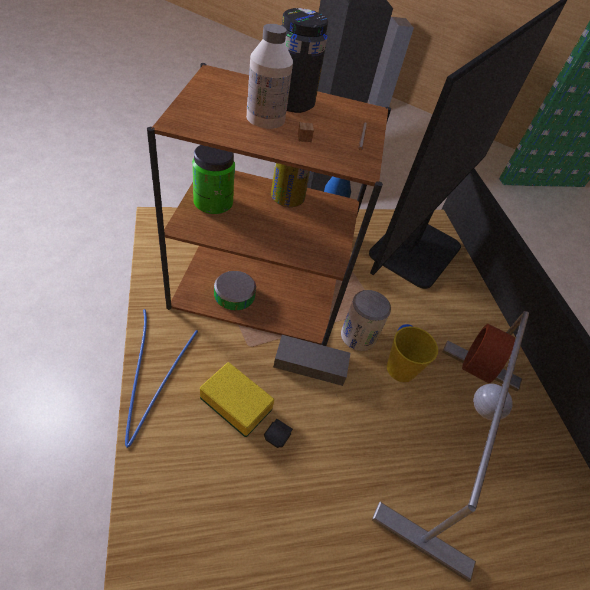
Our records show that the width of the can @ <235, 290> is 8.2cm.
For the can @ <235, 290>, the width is 8.2cm.
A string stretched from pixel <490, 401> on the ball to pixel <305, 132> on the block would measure 48.5cm.
